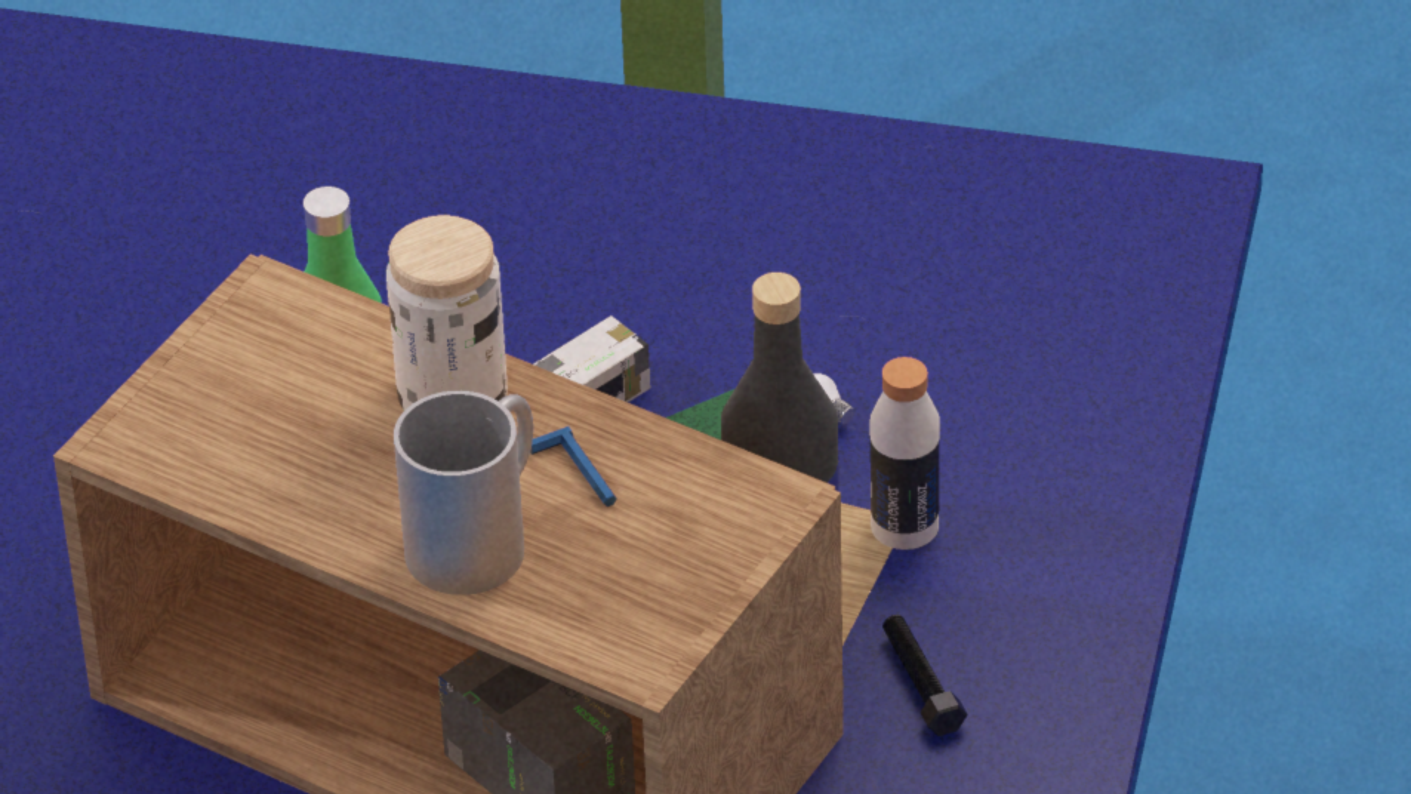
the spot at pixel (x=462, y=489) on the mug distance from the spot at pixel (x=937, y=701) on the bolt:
0.4 m
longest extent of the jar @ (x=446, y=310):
0.1 m
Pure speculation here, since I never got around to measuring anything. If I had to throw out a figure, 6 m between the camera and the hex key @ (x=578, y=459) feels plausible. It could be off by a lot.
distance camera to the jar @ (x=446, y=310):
3.4 m
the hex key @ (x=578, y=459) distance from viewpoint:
3.5 m
